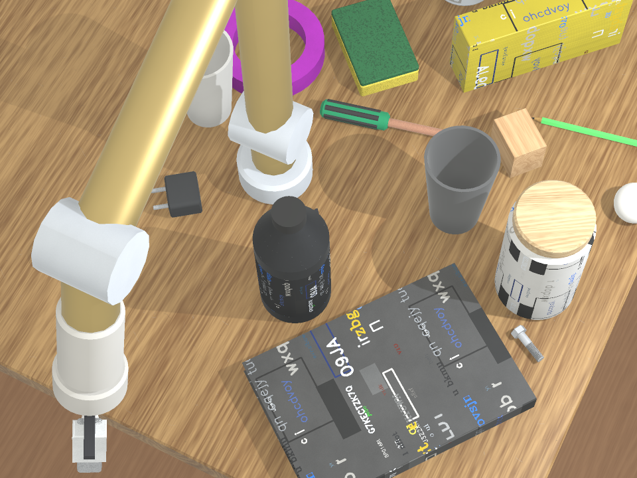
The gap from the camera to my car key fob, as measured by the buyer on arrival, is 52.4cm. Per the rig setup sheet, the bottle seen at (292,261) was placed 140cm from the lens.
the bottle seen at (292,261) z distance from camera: 140cm
